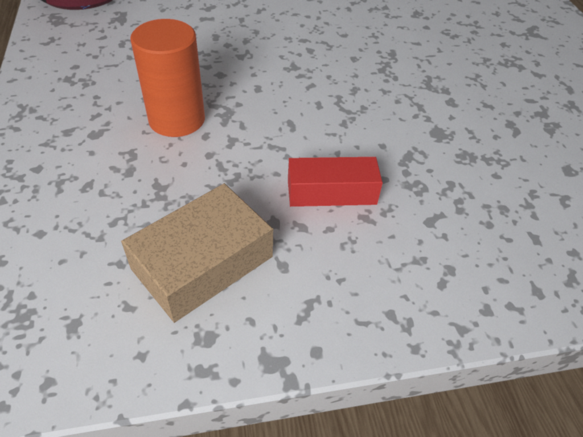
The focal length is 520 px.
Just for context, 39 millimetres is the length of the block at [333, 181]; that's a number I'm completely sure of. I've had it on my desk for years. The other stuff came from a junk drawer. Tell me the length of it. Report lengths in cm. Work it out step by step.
Physical size = 3.9 cm, as given
No estimate is needed, so the answer is 3.9 cm.
